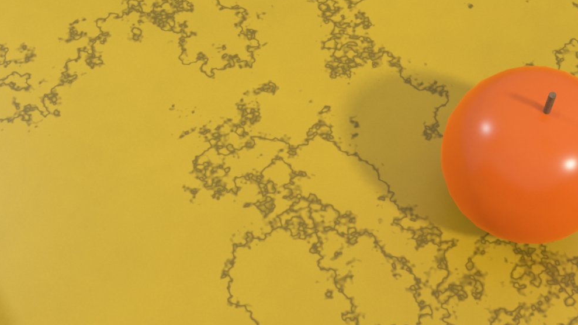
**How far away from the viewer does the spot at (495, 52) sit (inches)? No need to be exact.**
15

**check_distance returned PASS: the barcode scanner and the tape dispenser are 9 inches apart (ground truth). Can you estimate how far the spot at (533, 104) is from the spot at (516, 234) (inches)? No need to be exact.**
2

